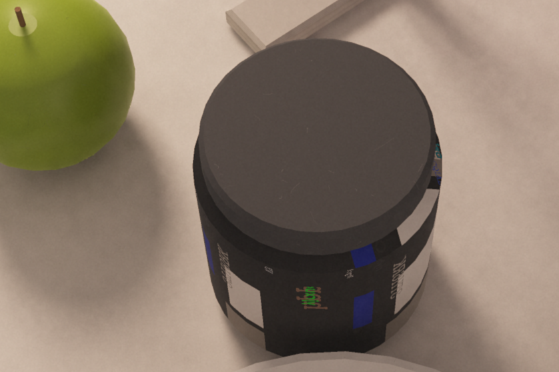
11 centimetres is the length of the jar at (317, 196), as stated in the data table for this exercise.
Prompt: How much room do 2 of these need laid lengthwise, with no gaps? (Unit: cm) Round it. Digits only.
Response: 22

